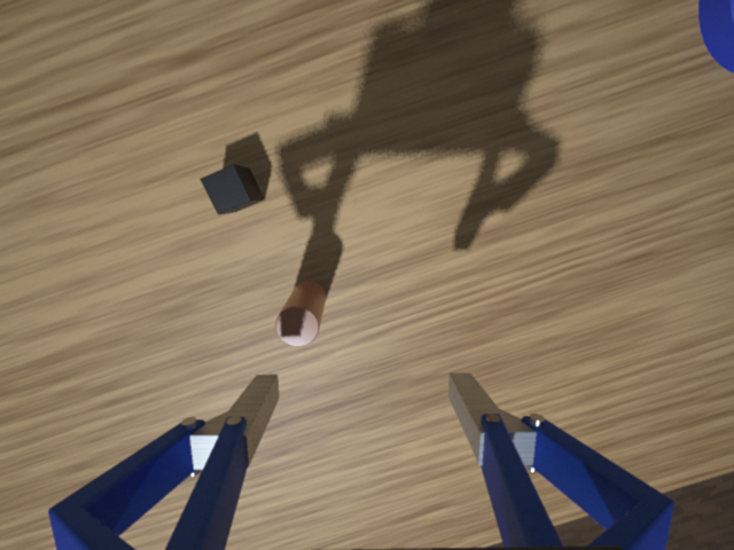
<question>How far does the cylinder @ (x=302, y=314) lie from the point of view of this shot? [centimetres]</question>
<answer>17.4 centimeters</answer>
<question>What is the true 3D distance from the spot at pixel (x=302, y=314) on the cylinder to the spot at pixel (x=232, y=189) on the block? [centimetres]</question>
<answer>7.6 centimeters</answer>
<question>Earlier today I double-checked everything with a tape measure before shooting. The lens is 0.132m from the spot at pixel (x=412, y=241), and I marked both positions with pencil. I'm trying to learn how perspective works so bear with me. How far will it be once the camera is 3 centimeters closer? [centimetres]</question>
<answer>10.2 centimeters</answer>
